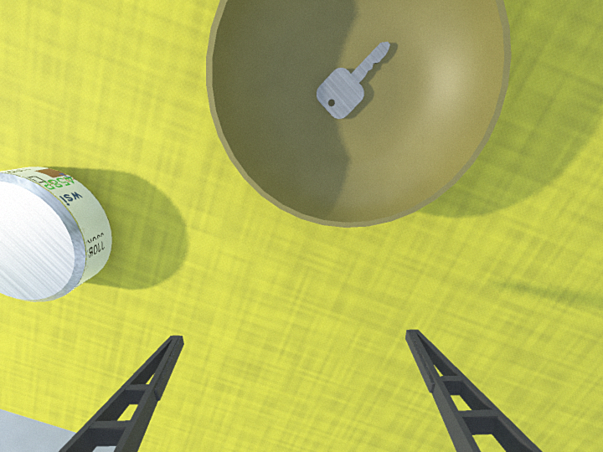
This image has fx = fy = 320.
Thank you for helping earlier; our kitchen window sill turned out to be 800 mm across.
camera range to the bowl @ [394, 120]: 188 mm
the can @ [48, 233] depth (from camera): 190 mm
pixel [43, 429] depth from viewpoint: 427 mm
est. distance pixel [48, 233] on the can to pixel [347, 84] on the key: 196 mm
